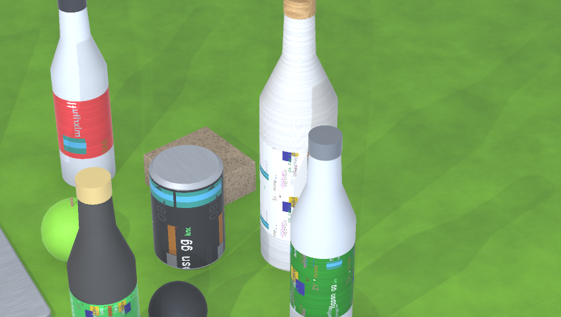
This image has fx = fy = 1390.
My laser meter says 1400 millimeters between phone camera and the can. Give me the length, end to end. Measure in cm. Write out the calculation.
Depth = 140.0 cm (given)
Edges: (185, 145), (188, 269)
Size in the image = sqrt((188 - 185)^2 + (269 - 145)^2) = 124 px
Actual size = depth * size in the image / focal length = 140.0 * 124 / 1390 = 12.5 cm
